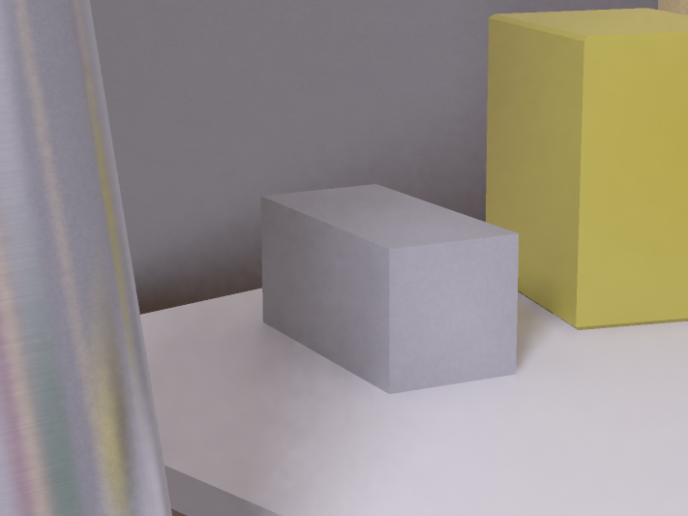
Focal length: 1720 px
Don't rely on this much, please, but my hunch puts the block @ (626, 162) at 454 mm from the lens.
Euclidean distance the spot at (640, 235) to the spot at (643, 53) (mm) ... 36
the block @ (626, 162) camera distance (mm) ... 341
